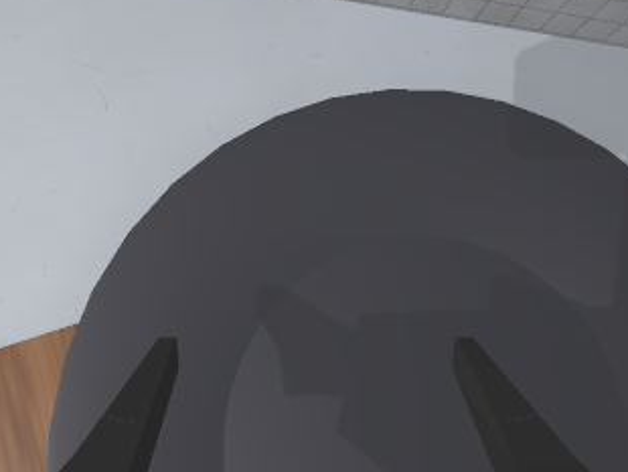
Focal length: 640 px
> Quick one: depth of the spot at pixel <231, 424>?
21 cm.
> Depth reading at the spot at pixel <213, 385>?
21 cm.
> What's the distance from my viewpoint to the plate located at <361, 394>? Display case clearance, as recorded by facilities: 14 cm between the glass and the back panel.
22 cm.
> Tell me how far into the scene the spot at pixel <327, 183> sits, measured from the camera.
23 cm.
